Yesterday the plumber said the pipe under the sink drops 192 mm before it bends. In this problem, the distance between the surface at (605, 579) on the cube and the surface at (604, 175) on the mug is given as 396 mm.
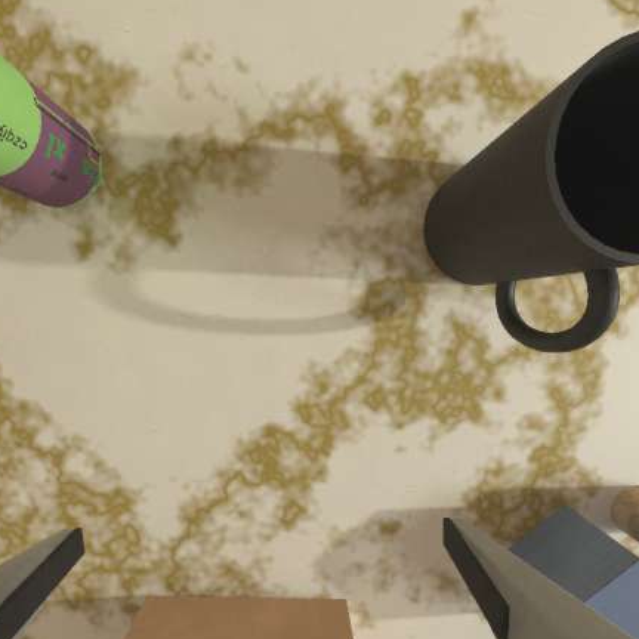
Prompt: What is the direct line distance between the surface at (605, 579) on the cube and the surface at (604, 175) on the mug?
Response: 396 mm

